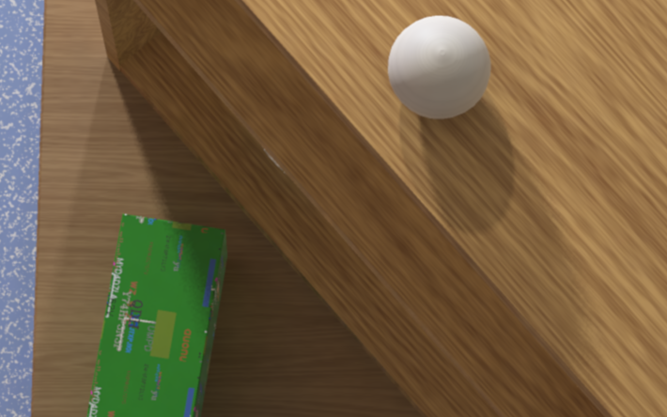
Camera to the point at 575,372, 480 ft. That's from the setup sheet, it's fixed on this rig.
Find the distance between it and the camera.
It looks closer to 4 ft, so I'd double-check that 480 ft.

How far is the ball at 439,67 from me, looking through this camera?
Roughly 4 ft.

